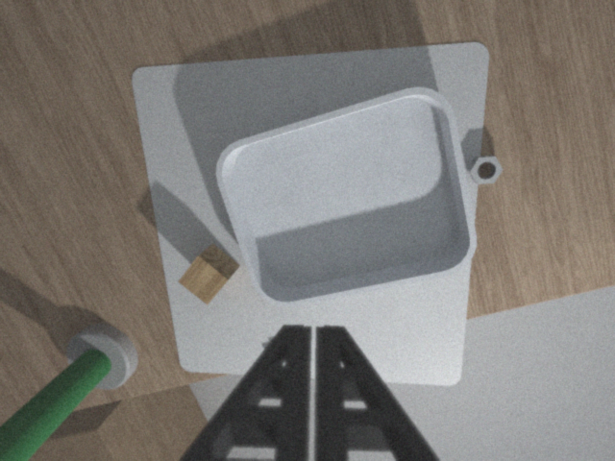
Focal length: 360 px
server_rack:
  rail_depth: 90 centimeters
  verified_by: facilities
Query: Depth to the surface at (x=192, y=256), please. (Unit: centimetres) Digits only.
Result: 43.4
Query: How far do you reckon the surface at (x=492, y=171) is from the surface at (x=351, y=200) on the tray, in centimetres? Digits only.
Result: 14.1
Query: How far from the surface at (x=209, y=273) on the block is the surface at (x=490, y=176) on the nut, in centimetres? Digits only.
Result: 30.4
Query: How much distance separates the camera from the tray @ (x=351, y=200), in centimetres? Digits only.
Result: 38.5
